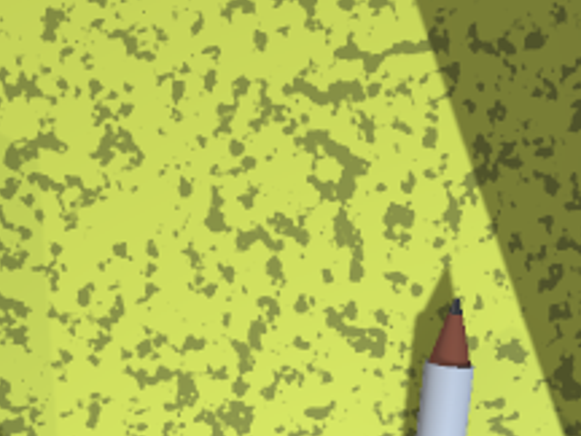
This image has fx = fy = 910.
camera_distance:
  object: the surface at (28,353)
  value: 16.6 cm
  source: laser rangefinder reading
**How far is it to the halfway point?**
8.3 cm

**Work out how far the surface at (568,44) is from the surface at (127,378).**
approx. 9.6 cm

